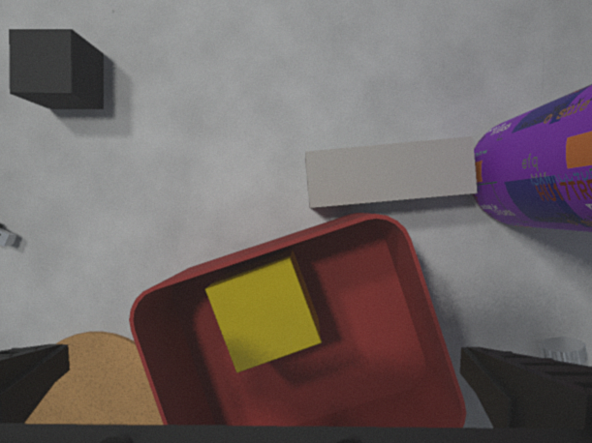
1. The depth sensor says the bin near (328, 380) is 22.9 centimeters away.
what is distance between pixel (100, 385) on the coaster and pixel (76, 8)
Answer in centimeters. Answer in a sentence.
I get 21.5 centimeters.
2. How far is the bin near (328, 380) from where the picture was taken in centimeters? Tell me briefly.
Based on your figure, 22.9 centimeters.
